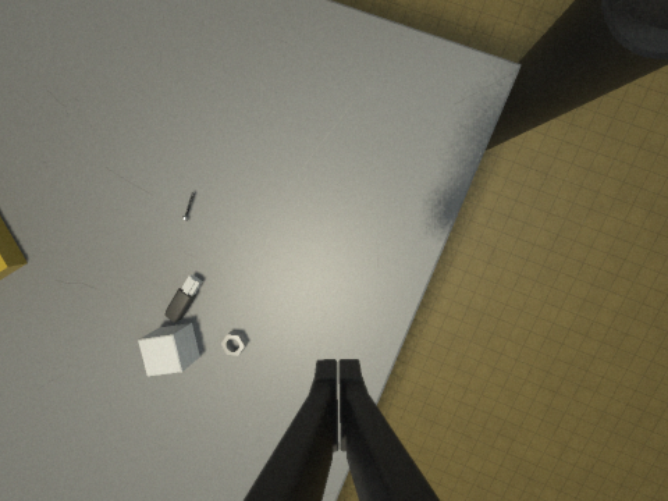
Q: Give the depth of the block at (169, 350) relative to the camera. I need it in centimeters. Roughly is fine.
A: 36 cm
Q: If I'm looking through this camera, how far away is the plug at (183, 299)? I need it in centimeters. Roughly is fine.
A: 37 cm
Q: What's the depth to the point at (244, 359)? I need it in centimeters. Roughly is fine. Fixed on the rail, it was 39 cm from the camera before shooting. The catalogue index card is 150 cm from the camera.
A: 39 cm
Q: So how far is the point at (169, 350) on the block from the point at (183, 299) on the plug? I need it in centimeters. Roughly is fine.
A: 5 cm
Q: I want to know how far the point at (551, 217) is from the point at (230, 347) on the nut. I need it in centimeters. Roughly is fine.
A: 99 cm
